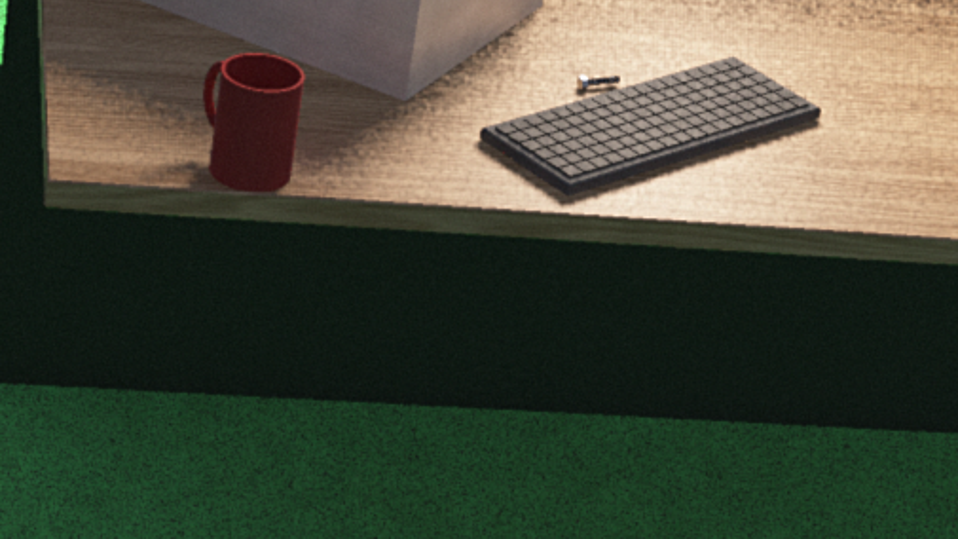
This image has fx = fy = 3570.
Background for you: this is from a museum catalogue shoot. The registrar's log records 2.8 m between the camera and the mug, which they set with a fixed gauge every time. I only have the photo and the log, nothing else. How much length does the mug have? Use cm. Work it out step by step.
Depth ≈ 280.0 cm (given)
Edges: (239, 188), (257, 54)
Apparent size = √((257 - 239)² + (188 - 54)²) = 135 px
Real size = depth · apparent size / focal length = 280.0 · 135 / 3570 = 10.6 cm
